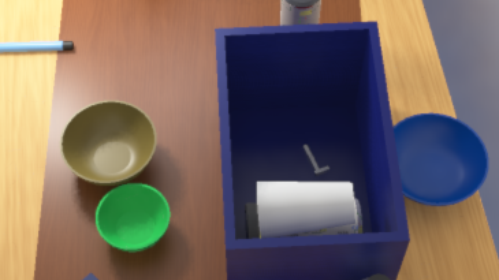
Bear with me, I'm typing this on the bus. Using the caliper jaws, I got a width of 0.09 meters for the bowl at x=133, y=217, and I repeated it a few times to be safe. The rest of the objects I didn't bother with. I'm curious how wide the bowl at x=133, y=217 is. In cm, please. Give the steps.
True size = 9.0 cm (your figure)
No estimate is needed, so the answer is 9.0 cm.
